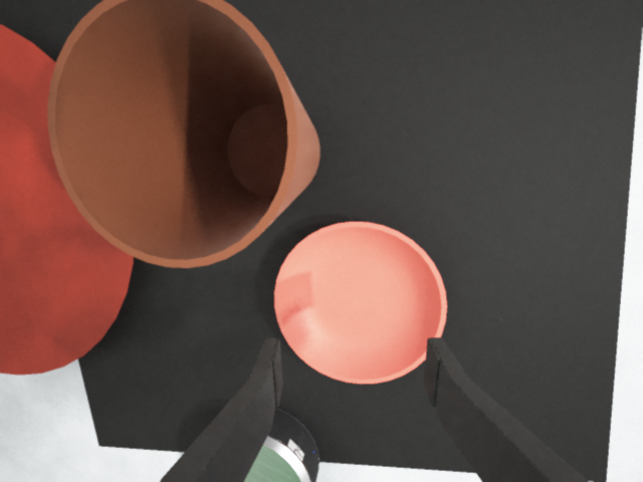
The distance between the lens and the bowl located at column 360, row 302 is 0.228 metres.
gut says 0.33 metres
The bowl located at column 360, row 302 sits 0.228 metres from the camera.
